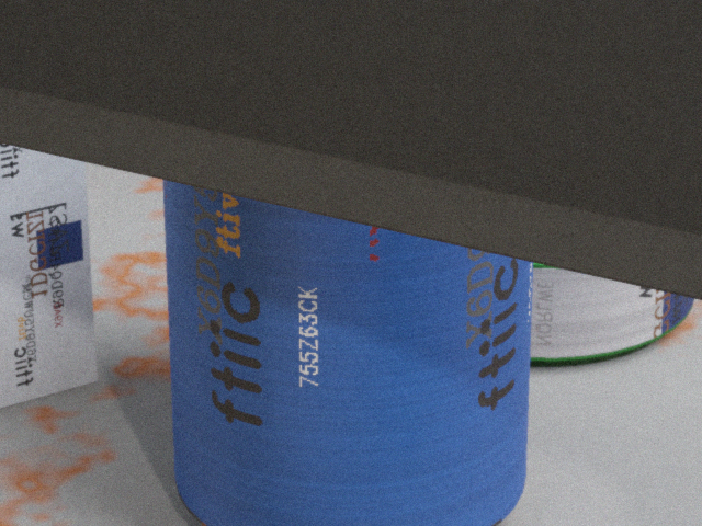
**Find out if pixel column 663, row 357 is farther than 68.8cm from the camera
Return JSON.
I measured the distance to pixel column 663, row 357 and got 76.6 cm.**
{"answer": true}

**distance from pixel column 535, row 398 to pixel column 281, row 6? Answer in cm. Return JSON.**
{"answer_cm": 28.5}

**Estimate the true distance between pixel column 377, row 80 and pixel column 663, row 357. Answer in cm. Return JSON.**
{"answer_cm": 31}

